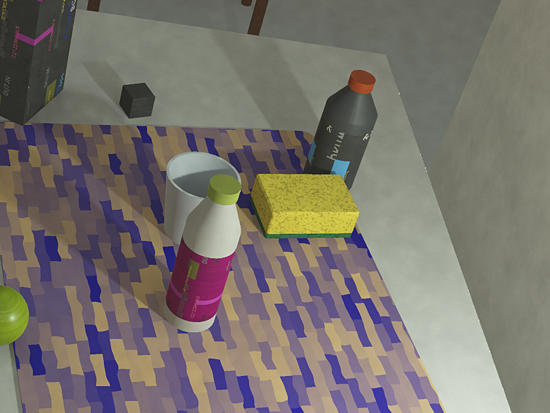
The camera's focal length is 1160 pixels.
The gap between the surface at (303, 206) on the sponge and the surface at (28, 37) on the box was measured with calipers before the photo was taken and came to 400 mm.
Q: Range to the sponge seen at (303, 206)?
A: It's 1455 mm away.
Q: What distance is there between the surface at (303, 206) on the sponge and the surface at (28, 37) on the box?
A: I get 400 mm.
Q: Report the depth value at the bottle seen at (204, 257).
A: 1231 mm.
